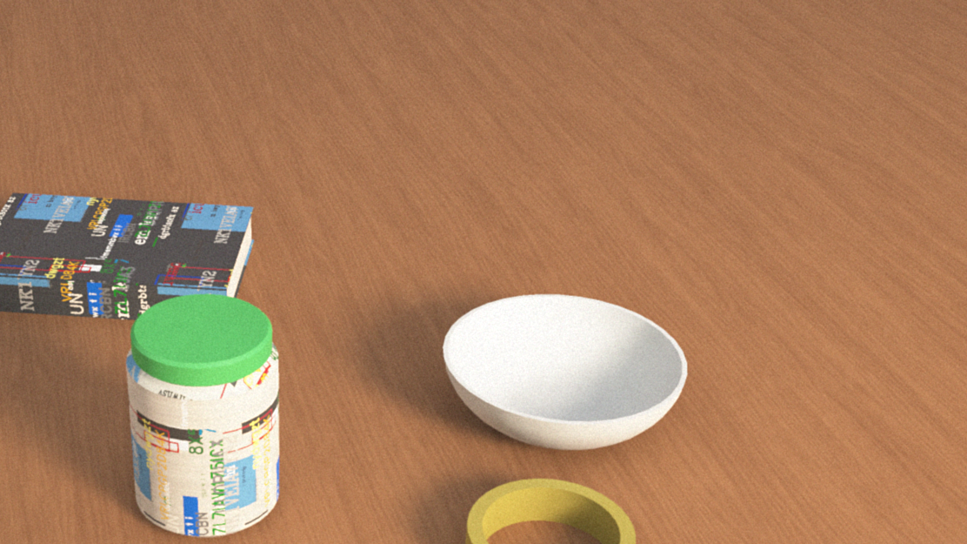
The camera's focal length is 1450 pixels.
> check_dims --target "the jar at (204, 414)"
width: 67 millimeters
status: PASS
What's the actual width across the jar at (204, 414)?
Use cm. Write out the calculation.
Actual size = 6.7 cm (from the question)
Answer: 6.7 cm
